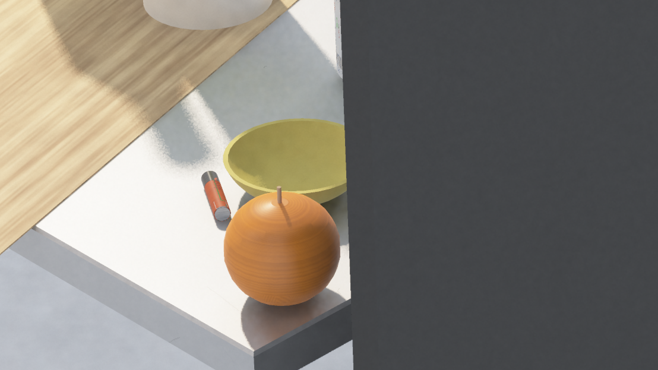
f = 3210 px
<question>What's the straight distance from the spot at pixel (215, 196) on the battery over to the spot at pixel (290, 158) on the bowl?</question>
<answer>Roughly 0.07 m.</answer>
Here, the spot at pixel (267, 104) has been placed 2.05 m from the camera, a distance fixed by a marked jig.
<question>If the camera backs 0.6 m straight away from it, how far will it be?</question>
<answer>It works out to 2.65 m.</answer>
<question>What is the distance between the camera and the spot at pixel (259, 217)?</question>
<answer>The camera is 1.82 m from the spot at pixel (259, 217).</answer>
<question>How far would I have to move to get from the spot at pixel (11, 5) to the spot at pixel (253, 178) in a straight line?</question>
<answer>It comes to 0.3 m.</answer>
